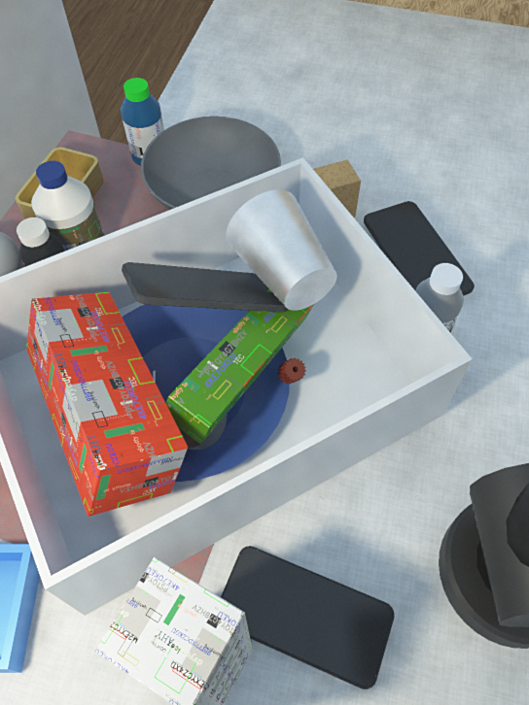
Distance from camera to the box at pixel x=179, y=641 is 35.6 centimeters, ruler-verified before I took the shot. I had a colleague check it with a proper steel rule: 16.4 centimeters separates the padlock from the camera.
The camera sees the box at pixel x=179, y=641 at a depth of 35.6 centimeters.
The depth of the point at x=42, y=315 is 55.1 centimeters.
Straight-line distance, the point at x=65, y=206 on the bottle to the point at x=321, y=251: 25.7 centimeters.
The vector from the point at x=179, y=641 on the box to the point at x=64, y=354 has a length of 25.8 centimeters.
